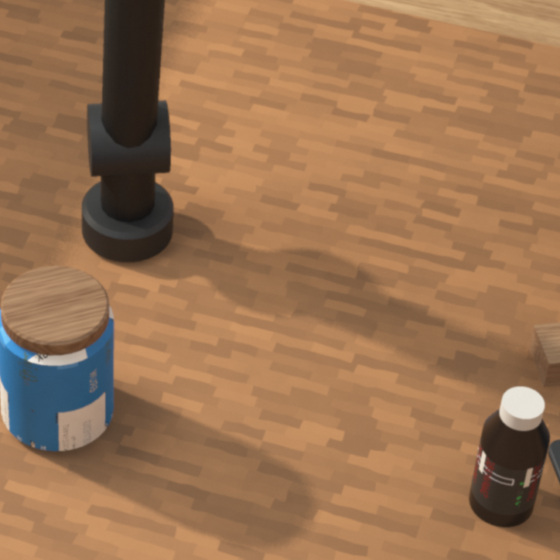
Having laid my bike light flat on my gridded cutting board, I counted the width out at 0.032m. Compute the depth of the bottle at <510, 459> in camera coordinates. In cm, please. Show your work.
Actual size ≈ 4.8 cm
Endpoints: (478, 449), (544, 464)
Apparent size = √((544 - 478)² + (464 - 449)²) = 68 px
Focal length ≈ 2050 px
Distance = focal length × actual size / apparent size = 2050 × 4.8 / 68 = 144.7 cm
